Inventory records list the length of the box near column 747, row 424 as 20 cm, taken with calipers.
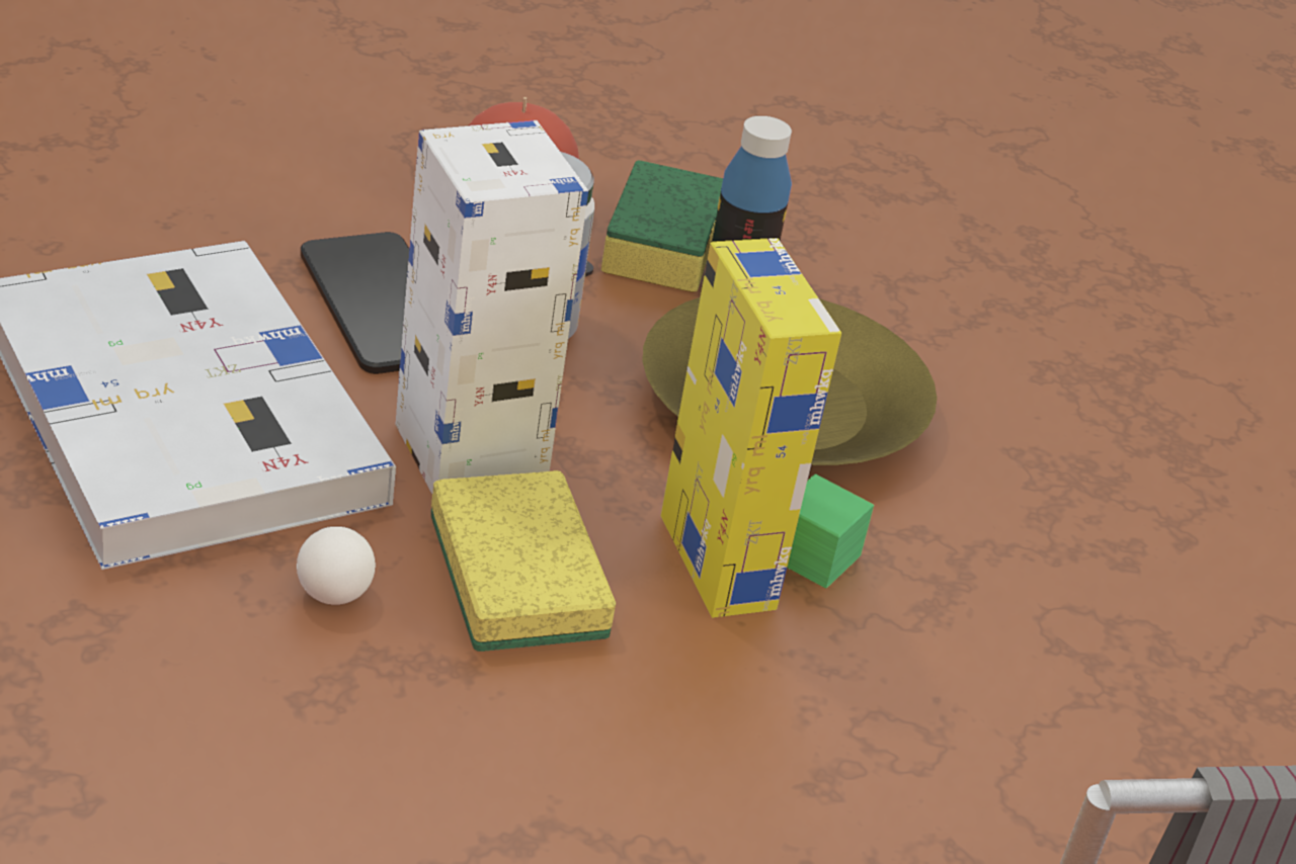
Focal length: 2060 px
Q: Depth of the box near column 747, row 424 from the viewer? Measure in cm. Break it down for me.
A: Actual span ≈ 20.0 cm (as stated)
Edges: (715, 616), (783, 247)
Apparent span = √((783 - 715)² + (616 - 247)²) = 375 px
Distance = focal length · actual span / apparent span = 2060 · 20.0 / 375 = 109.9 cm
